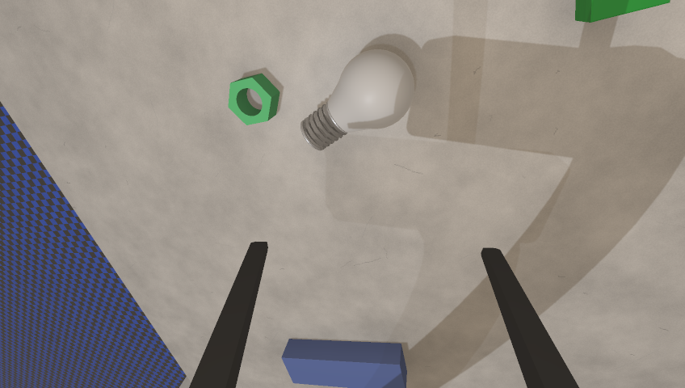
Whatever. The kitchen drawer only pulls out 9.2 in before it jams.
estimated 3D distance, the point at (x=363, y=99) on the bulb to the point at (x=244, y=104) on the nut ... 4.2 in
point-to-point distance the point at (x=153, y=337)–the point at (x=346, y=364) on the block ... 89.9 in
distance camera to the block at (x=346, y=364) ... 14.2 in
